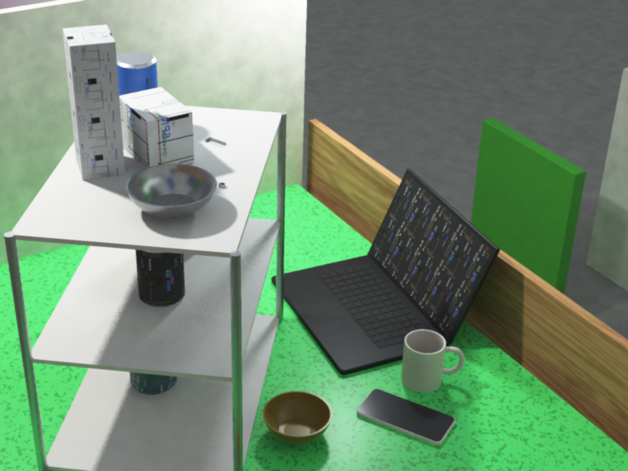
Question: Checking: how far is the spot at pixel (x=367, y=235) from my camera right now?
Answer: 236 cm.

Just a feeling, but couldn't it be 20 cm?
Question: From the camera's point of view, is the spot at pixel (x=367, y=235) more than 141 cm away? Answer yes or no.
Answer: Yes.

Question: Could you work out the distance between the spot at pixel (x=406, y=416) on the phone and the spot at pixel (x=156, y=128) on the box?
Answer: 65 cm.

